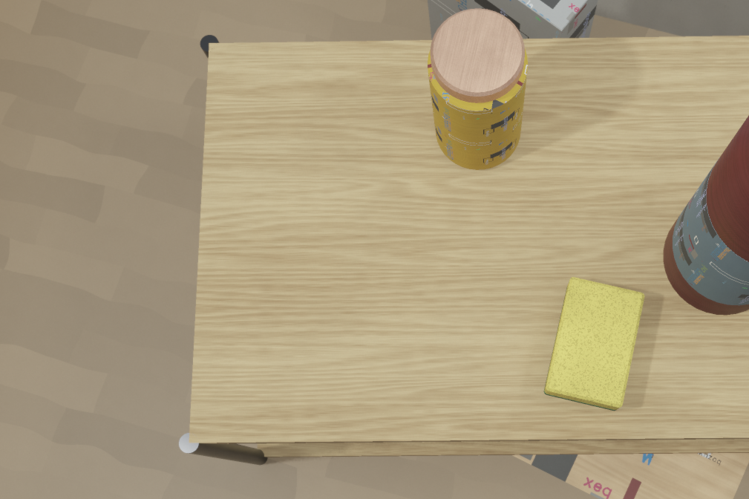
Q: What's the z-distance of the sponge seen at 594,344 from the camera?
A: In camera coordinates, the sponge seen at 594,344 has a depth of 74.2 cm.
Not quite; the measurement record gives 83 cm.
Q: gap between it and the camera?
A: Seen from the camera, the sponge seen at 594,344 lies at a depth of 83 cm.
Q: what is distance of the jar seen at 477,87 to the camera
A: The z-distance from the camera to the jar seen at 477,87 is 73.8 cm.
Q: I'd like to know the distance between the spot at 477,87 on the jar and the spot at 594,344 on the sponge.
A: From the spot at 477,87 on the jar to the spot at 594,344 on the sponge it is 23.1 cm.
